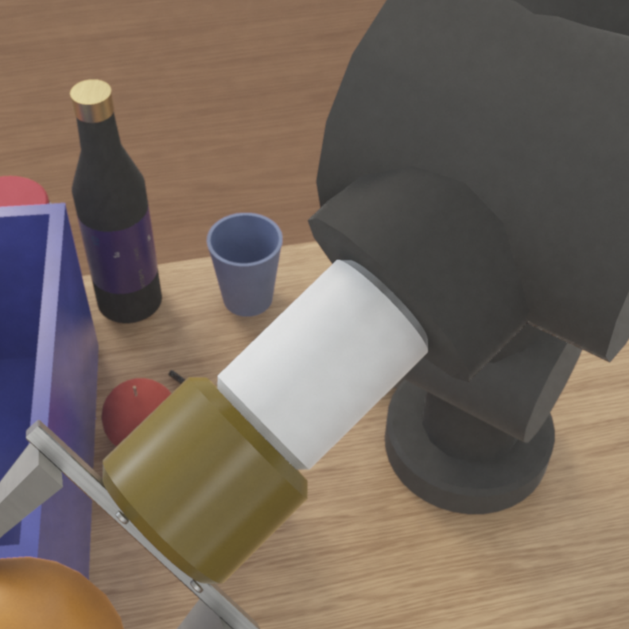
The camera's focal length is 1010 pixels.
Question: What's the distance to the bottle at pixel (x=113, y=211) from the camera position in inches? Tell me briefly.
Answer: Maybe 31.9 in.

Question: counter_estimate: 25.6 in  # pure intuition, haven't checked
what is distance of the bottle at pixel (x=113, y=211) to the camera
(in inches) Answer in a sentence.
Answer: That's 31.9 in.

